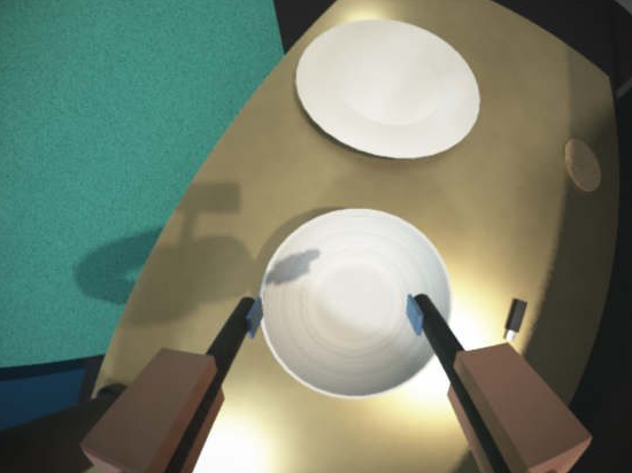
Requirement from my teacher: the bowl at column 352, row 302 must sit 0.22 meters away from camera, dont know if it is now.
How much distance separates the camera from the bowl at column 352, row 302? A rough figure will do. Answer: 0.29 meters
